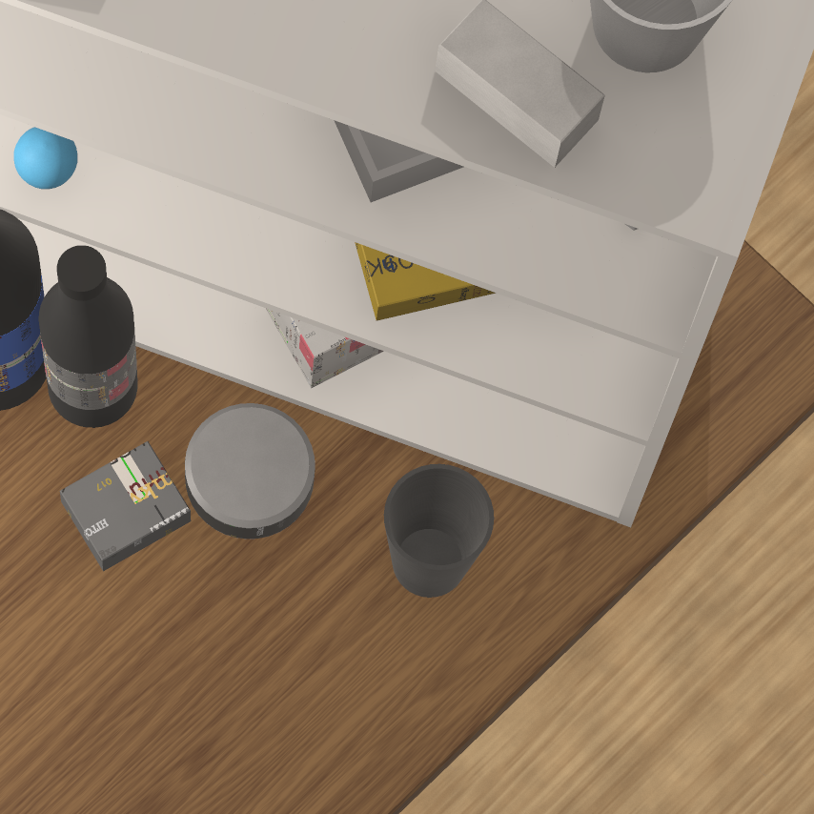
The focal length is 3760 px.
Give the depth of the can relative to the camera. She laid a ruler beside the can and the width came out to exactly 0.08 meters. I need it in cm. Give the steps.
Actual size = 8.0 cm (given)
Endpoints: (185, 471), (314, 471)
Apparent size = 314 − 185 = 129 px
Depth = focal length × actual size ÷ apparent size = 3760 × 8.0 ÷ 129 = 233.2 cm
